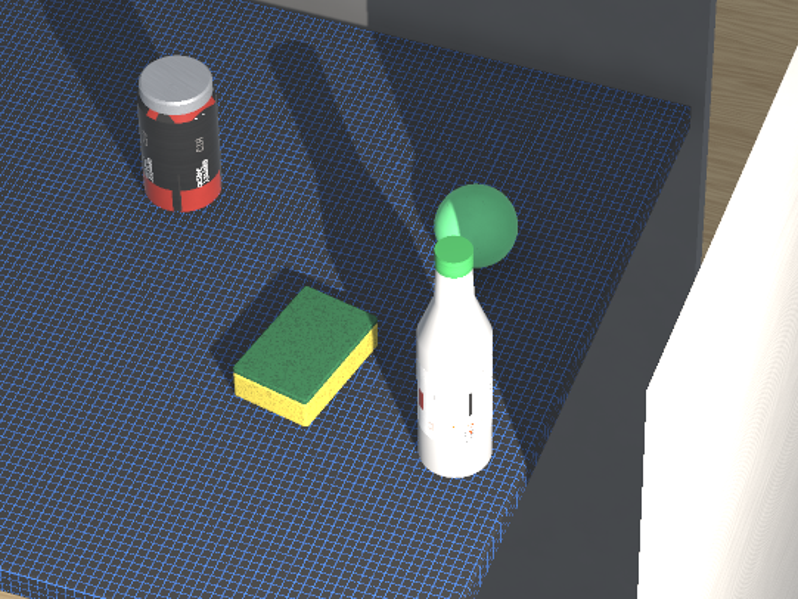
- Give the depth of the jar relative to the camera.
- That's 3.24 m.
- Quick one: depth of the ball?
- Approximately 3.22 m.
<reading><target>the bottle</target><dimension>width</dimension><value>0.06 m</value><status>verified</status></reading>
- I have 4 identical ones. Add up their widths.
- That comes to 0.24 m.
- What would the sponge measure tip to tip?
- 0.12 m end to end.
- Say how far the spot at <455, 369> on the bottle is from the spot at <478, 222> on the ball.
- 0.25 m
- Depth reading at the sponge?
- Depth: 3.26 m.
